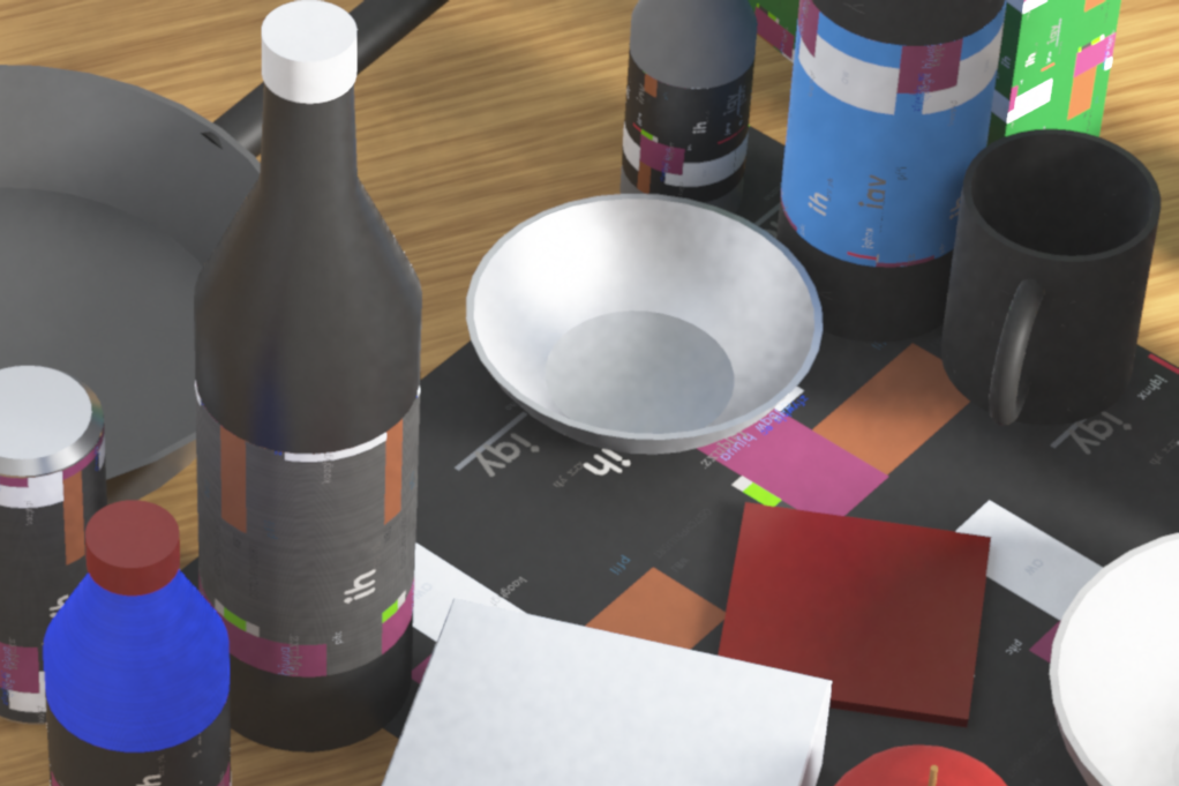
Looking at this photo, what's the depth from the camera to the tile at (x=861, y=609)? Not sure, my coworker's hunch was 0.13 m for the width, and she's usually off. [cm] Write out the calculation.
True span: about 9.1 cm
Edges: (730, 596), (979, 632)
Span in the image = sqrt((979 - 730)^2 + (632 - 596)^2) = 252 px
Focal length: about 4700 px
Depth = focal length * true span / span in the image = 4700 * 9.1 / 252 = 169.7 cm
